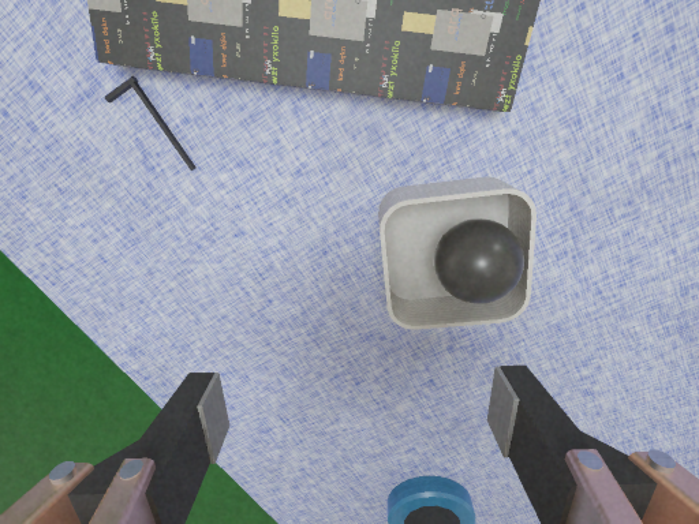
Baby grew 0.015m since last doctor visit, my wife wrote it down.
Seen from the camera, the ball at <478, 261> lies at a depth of 0.213m.
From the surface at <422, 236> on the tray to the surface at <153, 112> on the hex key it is 0.203m.
